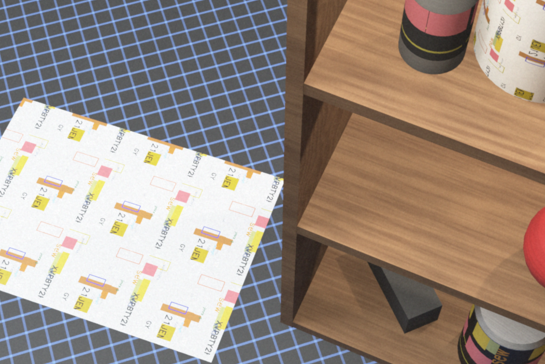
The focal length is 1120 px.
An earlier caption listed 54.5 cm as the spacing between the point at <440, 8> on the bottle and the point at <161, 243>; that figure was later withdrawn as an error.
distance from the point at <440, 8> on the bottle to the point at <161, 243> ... 53.4 cm
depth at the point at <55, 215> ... 113.5 cm
